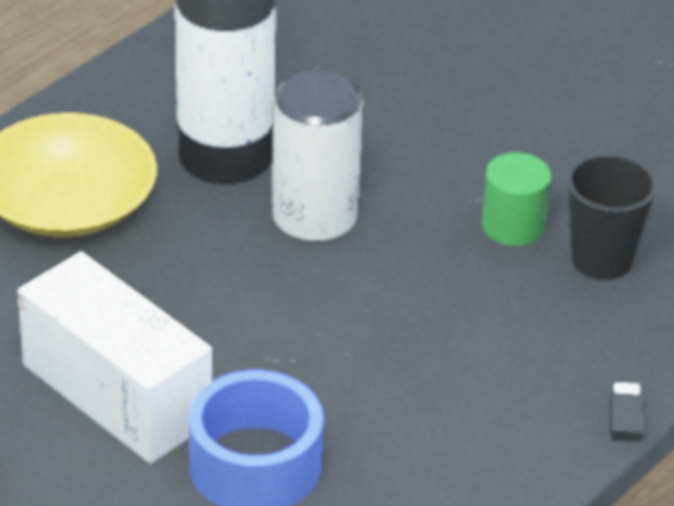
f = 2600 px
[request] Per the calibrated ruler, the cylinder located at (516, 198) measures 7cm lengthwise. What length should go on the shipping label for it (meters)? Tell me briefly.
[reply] 0.07 metres, as you mentioned.
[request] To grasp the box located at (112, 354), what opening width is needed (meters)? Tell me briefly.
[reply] 0.1 metres
